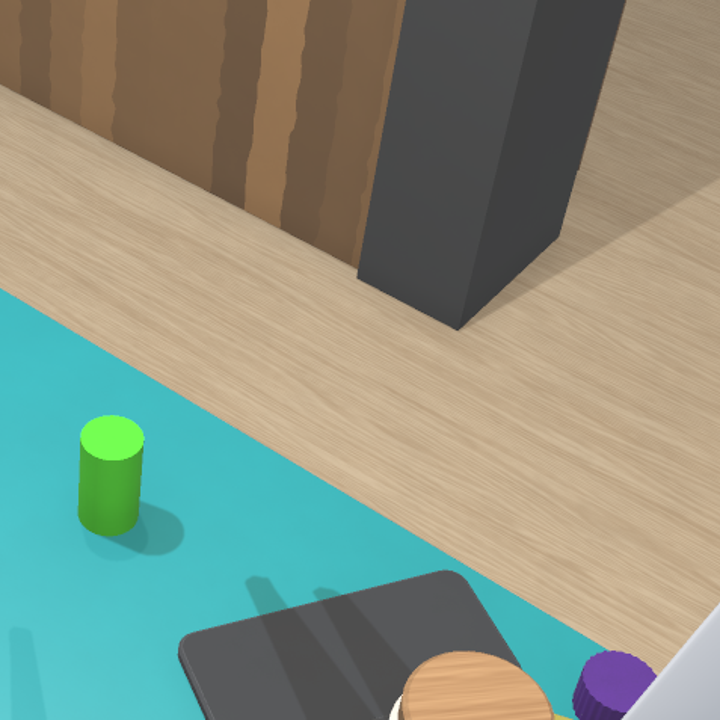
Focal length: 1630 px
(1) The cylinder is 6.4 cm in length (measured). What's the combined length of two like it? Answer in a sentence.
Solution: That would be 12.8 cm.
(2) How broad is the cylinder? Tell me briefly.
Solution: 3.1 cm wide.
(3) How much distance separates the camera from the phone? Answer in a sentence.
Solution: The depth is 79 cm.
